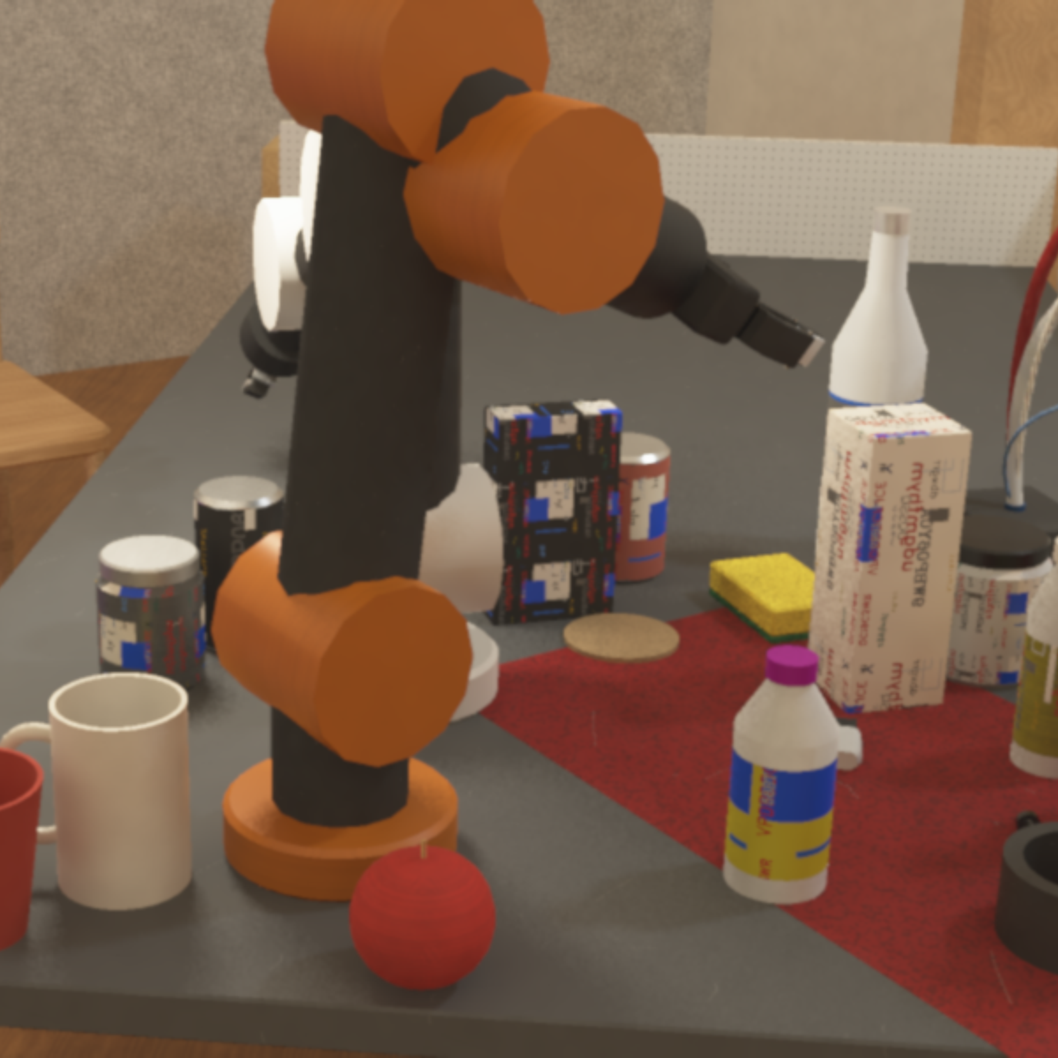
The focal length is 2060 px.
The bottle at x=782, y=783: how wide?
about 5.9 centimeters
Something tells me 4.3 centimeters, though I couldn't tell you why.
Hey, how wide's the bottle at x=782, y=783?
about 5.9 centimeters
